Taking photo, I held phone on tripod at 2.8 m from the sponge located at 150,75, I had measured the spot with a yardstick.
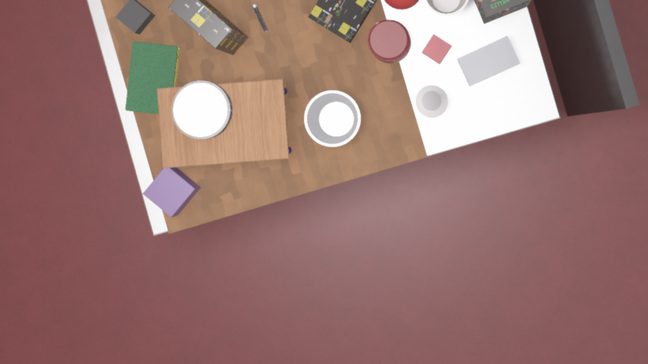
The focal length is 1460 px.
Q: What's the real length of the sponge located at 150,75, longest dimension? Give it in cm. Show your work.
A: Distance from the camera ≈ 280.0 cm (as stated)
Edge pixels: (148, 113), (156, 44)
Apparent size = √((156 − 148)² + (113 − 44)²) = 69 px
Real size = distance from the camera × apparent size / focal length = 280.0 × 69 / 1460 = 13.2 cm
